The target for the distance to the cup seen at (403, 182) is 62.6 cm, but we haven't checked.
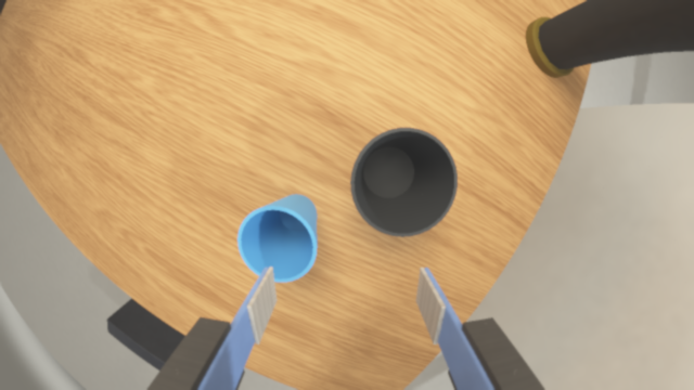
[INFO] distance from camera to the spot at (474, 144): 29.1 cm.
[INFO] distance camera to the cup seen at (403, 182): 29.5 cm.
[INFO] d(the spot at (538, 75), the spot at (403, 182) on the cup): 24.9 cm.
